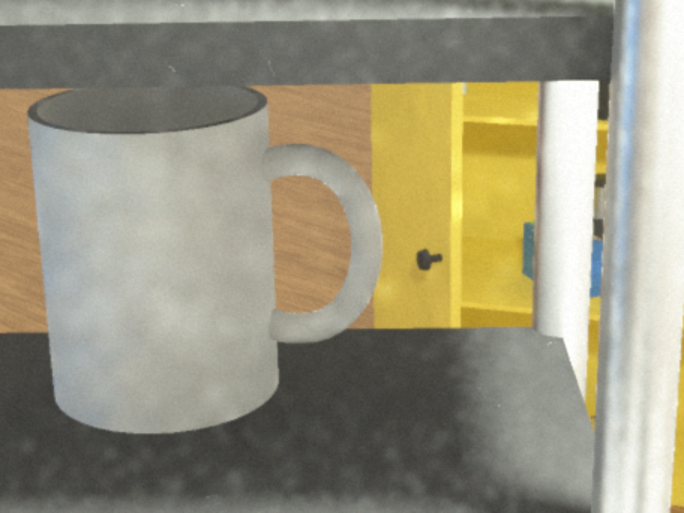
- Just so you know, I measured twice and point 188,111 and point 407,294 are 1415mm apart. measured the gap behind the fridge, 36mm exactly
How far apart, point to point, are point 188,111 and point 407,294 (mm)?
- 1415mm
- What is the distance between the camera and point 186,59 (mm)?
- about 345mm
